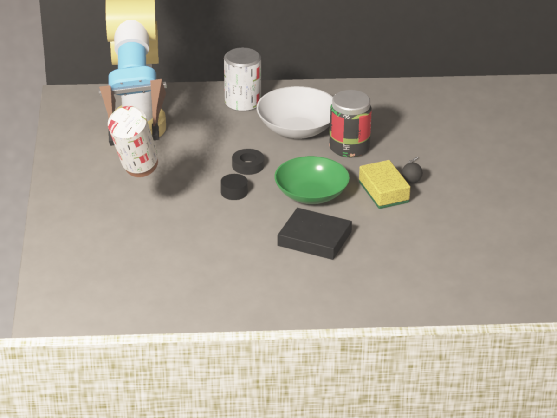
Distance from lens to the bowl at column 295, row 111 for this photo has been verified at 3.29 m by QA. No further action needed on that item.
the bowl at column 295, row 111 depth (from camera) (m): 3.29
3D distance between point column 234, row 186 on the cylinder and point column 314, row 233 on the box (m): 0.21
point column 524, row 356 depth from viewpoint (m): 2.45
